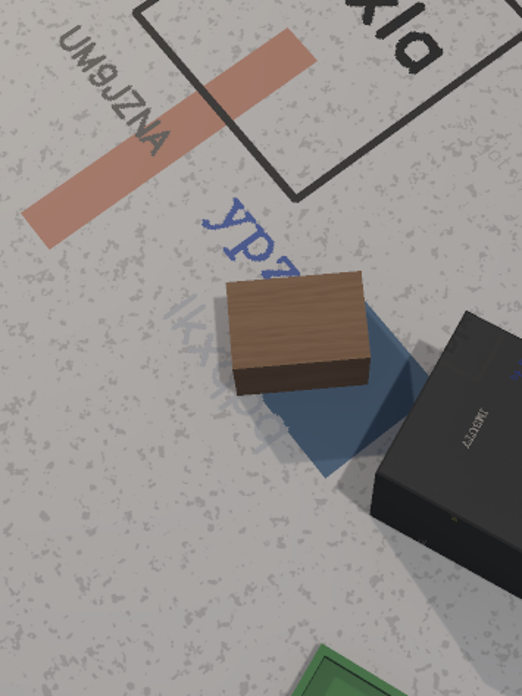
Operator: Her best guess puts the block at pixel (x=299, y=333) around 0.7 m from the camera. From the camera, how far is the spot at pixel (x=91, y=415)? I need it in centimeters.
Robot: About 58.3 centimetres from the camera.
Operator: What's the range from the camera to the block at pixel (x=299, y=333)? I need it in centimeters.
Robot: 55.4 centimetres or so.
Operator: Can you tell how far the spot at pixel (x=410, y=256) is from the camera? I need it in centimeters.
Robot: Roughly 59.8 centimetres from the viewpoint.
